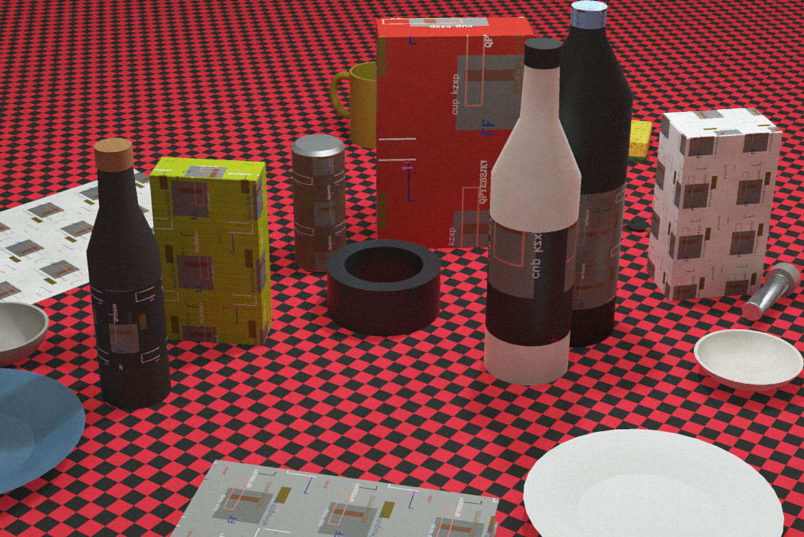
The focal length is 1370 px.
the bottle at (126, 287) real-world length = 23.6 cm
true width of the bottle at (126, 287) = 5.9 cm
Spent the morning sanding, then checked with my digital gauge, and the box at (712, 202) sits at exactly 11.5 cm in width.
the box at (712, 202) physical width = 11.5 cm
